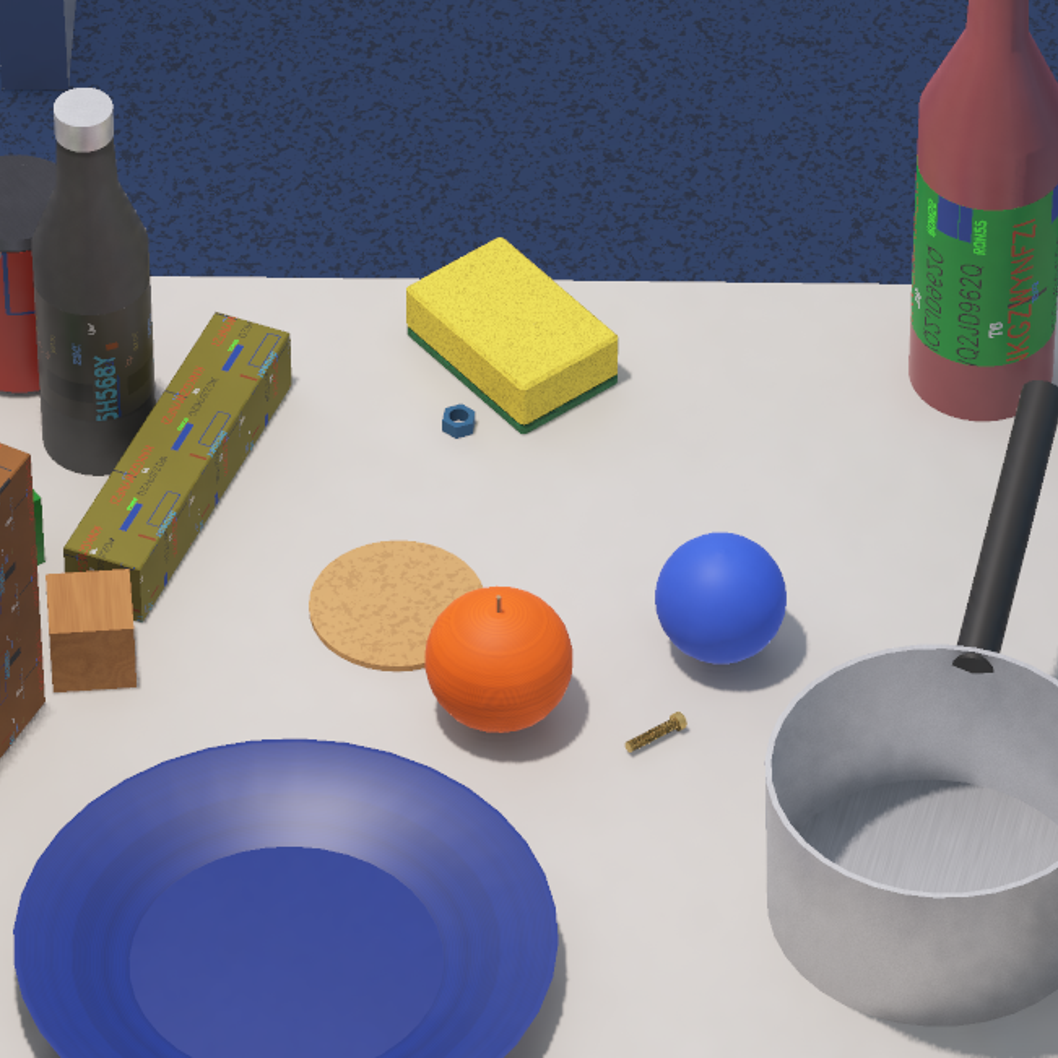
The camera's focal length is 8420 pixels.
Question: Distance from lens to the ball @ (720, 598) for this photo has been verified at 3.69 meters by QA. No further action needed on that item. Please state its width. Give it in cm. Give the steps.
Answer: Depth = 369.0 cm (as stated)
Endpoints: (674, 552), (766, 644)
Size in the image = sqrt((766 - 674)^2 + (644 - 552)^2) = 130 px
Actual size = depth * size in the image / focal length = 369.0 * 130 / 8420 = 5.7 cm
